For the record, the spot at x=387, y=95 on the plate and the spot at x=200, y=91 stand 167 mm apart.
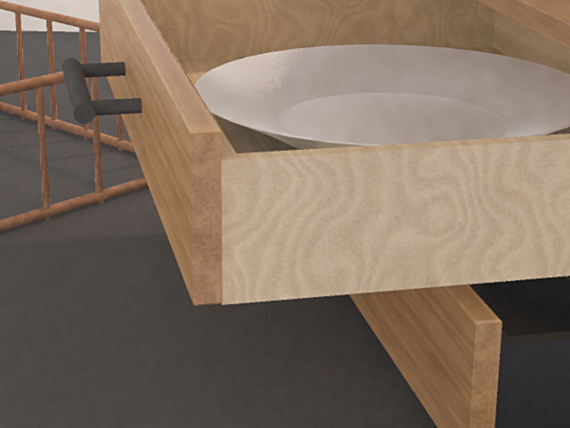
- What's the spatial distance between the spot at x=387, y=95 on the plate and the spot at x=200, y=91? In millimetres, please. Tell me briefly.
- It comes to 167 mm.
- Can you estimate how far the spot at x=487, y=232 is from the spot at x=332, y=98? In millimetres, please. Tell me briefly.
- Straight line: 354 mm.
